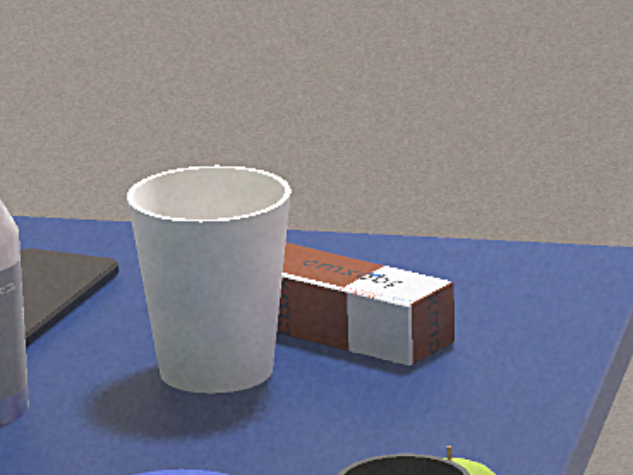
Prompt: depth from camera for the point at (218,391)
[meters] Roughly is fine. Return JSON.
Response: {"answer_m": 2.4}

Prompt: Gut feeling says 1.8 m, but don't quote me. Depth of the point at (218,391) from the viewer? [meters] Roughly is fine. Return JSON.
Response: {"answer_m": 2.4}

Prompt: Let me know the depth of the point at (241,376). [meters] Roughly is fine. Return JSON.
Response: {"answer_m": 2.4}

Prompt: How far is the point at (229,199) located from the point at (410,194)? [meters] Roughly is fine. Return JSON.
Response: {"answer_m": 2.4}

